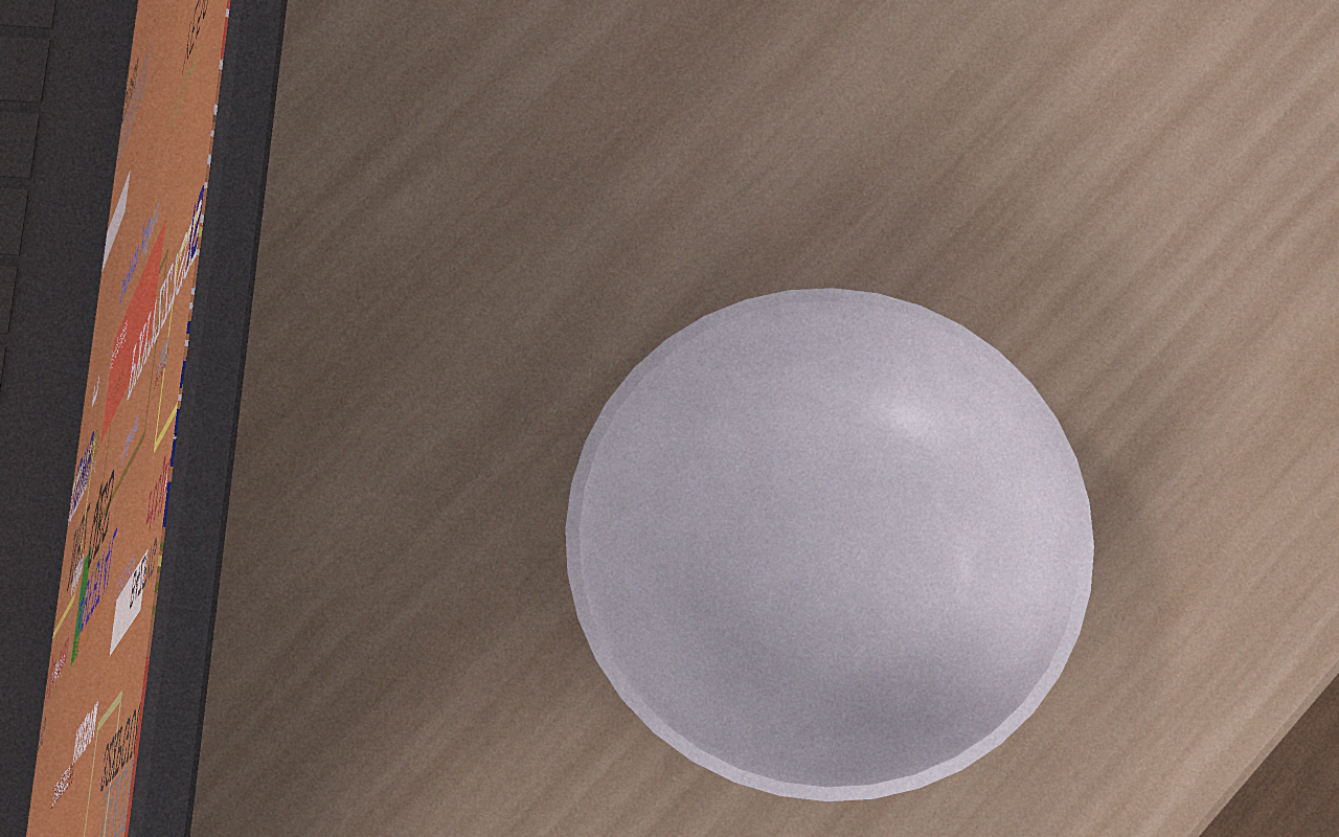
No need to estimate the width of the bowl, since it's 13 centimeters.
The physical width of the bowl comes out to 13 centimeters.
